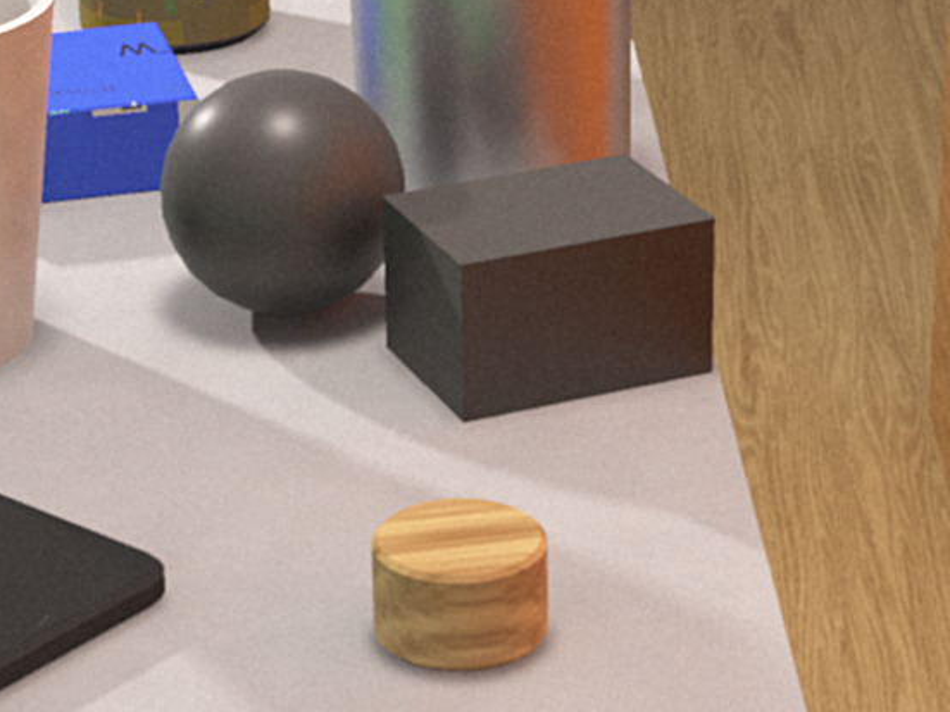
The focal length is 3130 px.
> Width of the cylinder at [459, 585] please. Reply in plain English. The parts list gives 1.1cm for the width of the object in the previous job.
Measured across, the cylinder at [459, 585] comes to 3.8cm.
